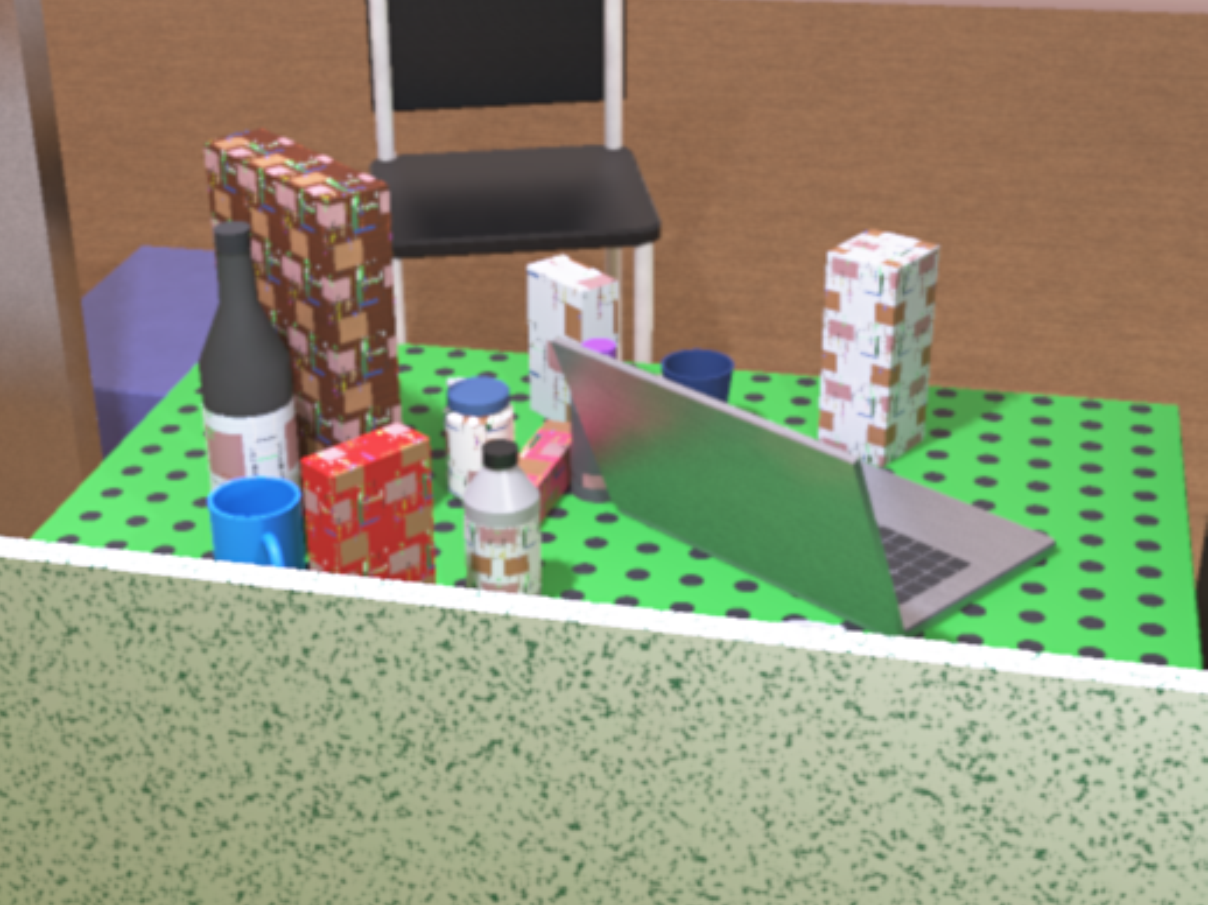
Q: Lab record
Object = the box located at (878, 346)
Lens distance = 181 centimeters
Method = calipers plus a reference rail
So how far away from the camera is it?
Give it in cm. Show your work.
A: Distance ≈ 181.0 cm, as given
No estimate is needed, so the answer is 181.0 cm.
